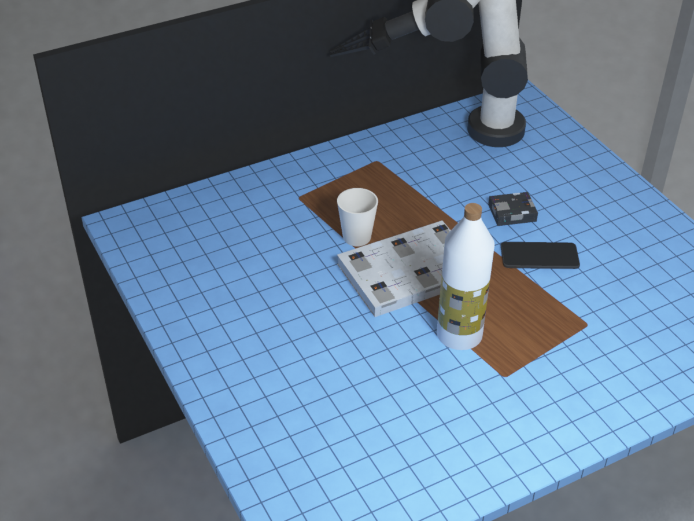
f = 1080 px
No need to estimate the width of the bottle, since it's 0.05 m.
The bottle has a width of 0.05 m.
